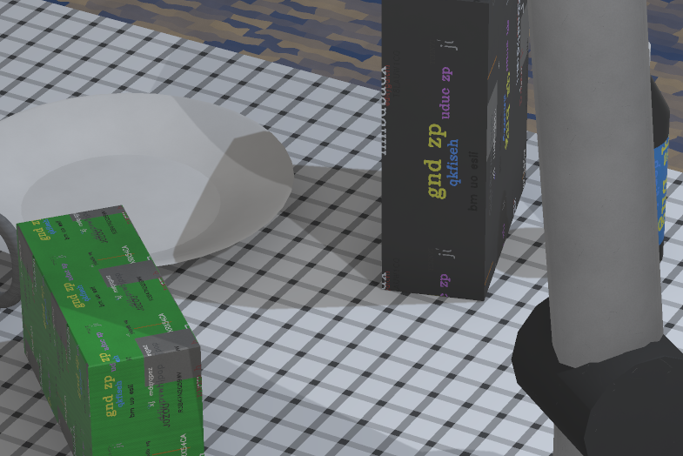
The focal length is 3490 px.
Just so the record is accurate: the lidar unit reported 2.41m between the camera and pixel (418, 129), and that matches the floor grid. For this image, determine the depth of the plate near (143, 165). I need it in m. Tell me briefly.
It's 2.63m away.

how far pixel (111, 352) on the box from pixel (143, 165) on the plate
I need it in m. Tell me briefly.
0.42m

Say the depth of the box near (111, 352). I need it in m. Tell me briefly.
2.23m.

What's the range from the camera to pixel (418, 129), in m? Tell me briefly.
That's 2.41m.

